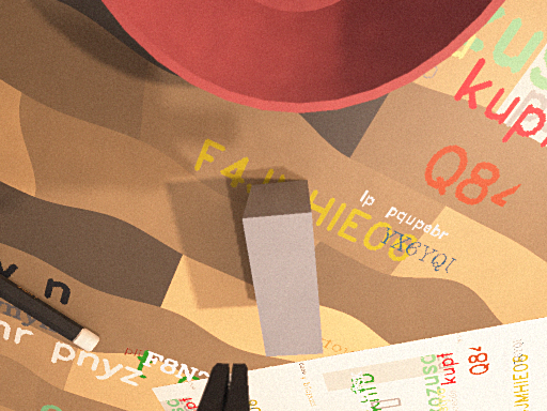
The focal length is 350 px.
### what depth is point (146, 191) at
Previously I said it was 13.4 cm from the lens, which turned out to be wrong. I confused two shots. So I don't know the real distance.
16.9 cm

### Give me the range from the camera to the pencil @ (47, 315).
19.4 cm

